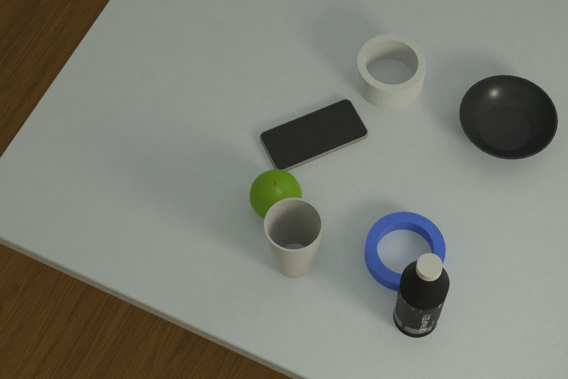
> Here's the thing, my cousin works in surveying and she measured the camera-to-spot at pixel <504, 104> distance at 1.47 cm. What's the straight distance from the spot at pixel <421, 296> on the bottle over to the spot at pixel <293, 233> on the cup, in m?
0.22 metres.
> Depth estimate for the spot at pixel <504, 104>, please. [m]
About 1.47 metres, going by the photo. Is 1.47 cm a typo?
